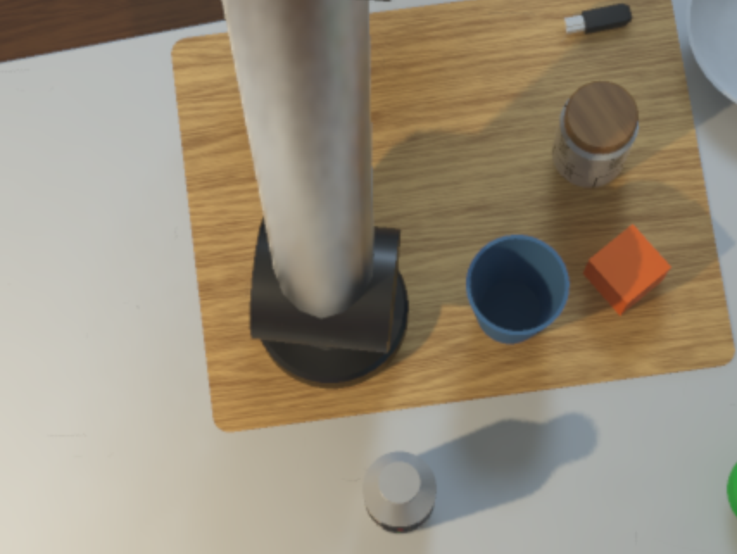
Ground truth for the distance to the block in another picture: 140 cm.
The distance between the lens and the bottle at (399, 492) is 118.9 cm.
